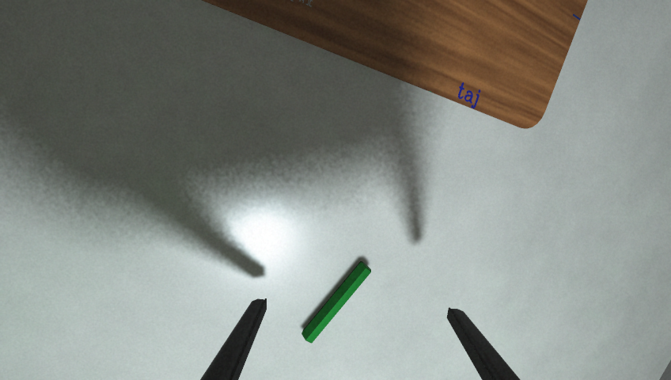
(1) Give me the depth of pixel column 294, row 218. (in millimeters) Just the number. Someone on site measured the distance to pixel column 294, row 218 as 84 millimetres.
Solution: 84
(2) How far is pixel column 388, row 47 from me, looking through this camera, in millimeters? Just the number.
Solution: 79
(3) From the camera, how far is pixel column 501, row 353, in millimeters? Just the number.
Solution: 135
